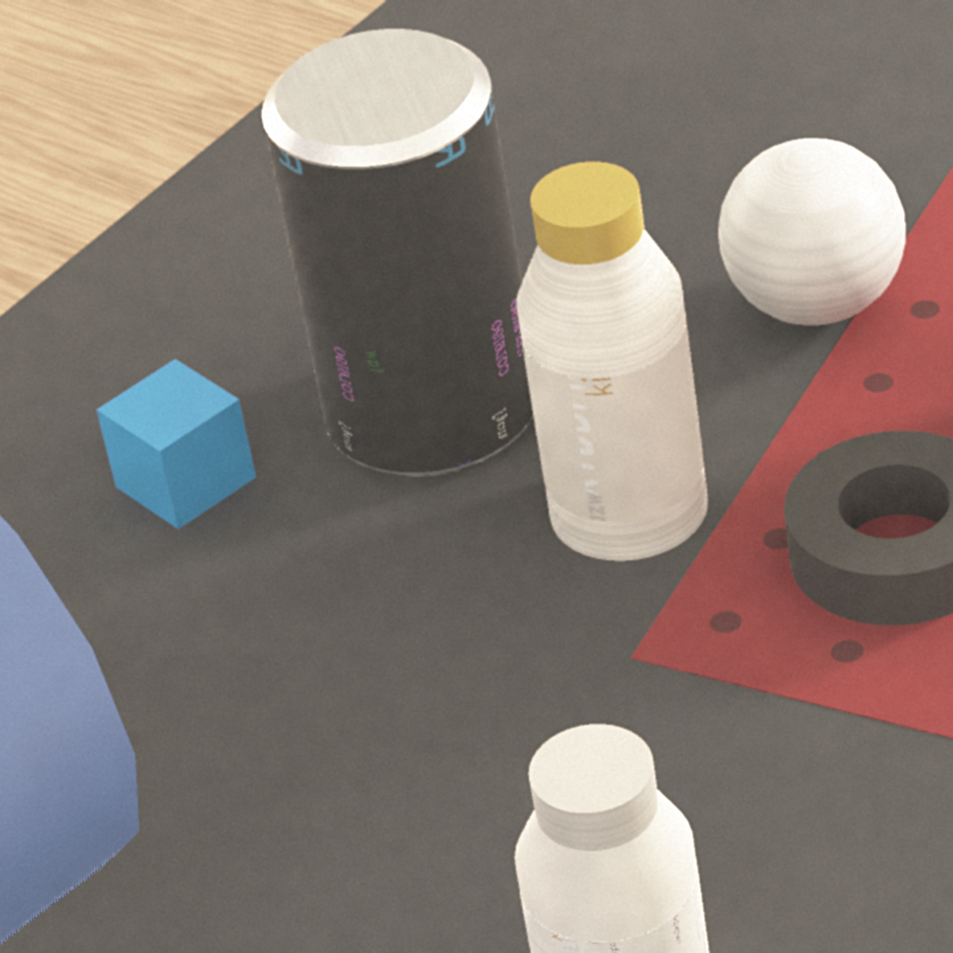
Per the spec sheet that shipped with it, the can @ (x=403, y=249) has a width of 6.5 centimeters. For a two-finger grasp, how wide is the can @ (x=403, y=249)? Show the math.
Actual span = 6.5 cm (given)
There's nothing to calculate: the width is 6.5 cm.
